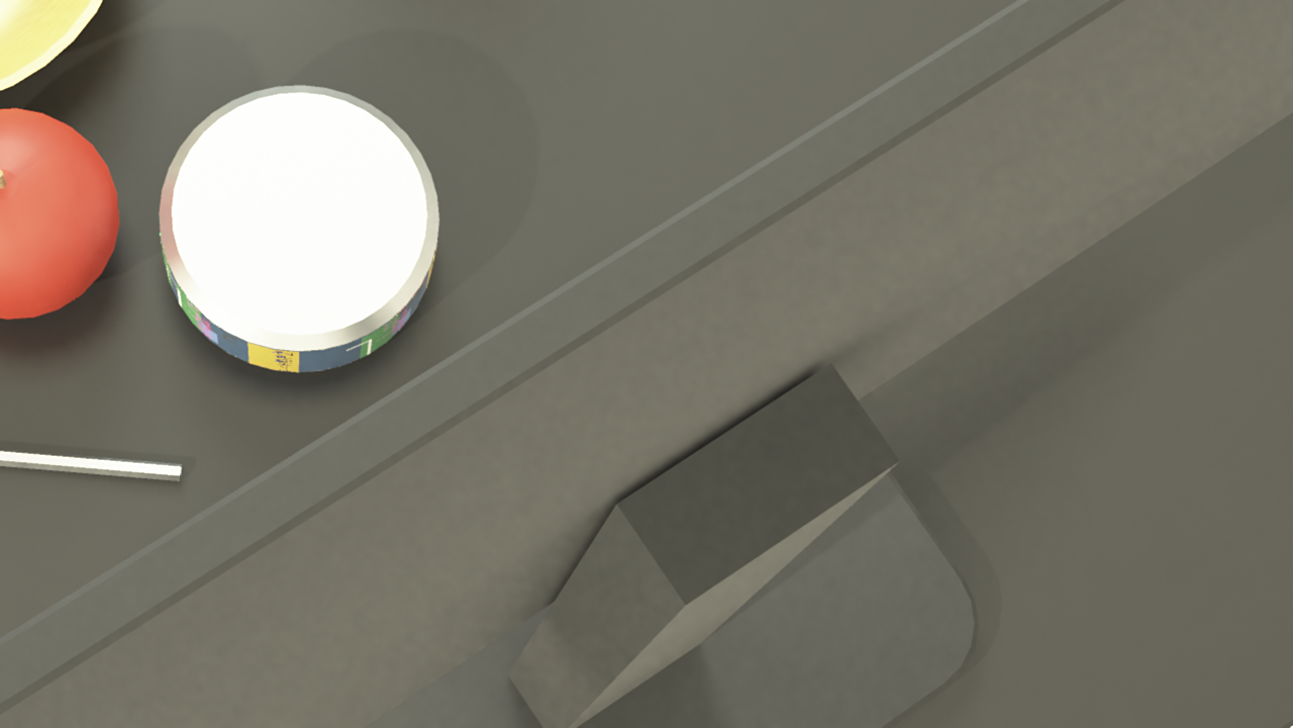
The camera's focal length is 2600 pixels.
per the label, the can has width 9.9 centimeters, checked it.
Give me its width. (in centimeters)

9.9

